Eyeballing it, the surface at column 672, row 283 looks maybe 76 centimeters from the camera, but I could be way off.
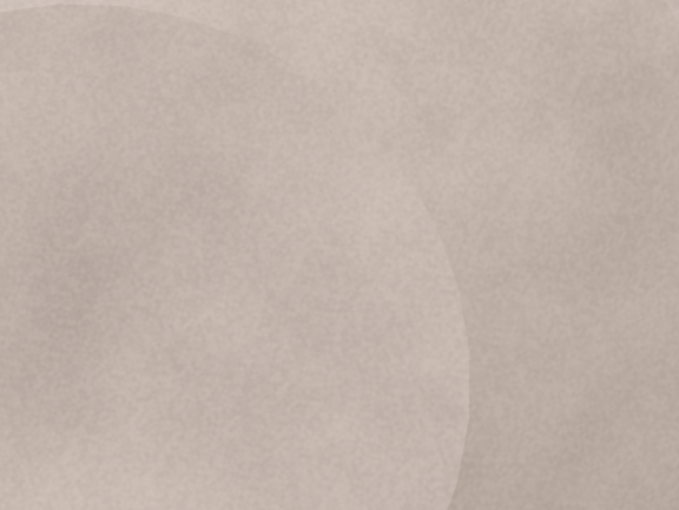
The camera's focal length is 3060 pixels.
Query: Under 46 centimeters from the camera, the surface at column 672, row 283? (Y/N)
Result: Y
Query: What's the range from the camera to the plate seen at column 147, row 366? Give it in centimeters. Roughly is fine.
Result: 40 centimeters
